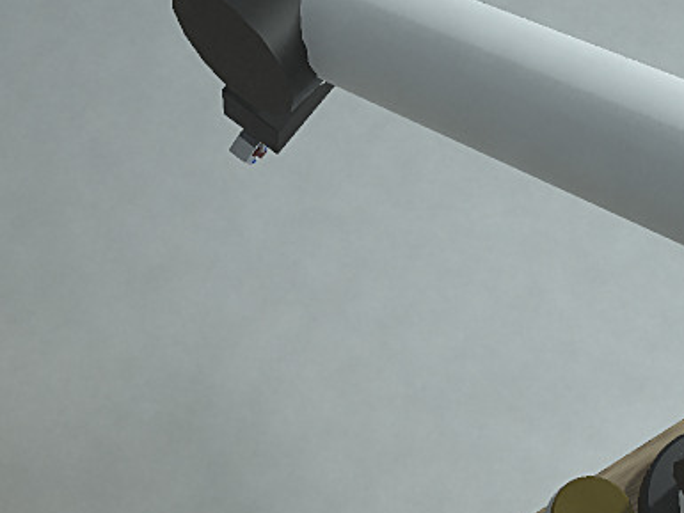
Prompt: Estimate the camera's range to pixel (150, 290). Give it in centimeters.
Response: 195.6 cm

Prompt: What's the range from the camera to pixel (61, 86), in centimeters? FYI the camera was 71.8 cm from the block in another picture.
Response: 216.3 cm

